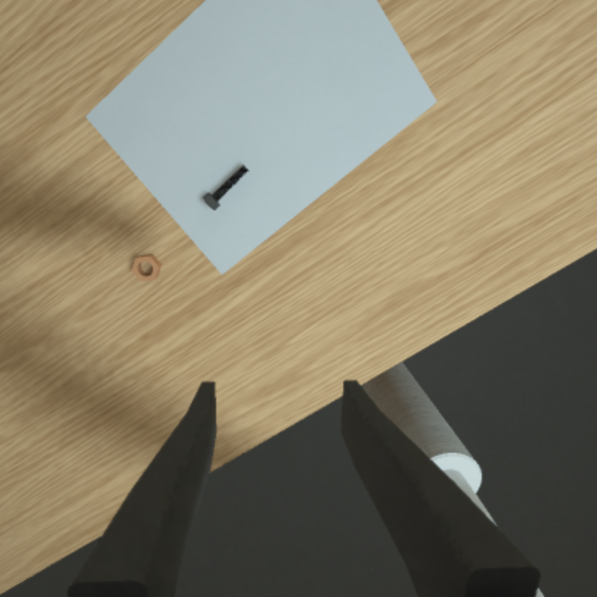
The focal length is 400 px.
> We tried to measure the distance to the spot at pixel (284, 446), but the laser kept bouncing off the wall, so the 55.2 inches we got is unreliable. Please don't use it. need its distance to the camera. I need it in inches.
The camera is 52.7 inches from the spot at pixel (284, 446).
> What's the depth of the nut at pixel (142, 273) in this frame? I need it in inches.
It's roughly 16.8 inches from the lens.
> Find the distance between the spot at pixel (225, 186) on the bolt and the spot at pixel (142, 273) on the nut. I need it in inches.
approx 5.1 inches
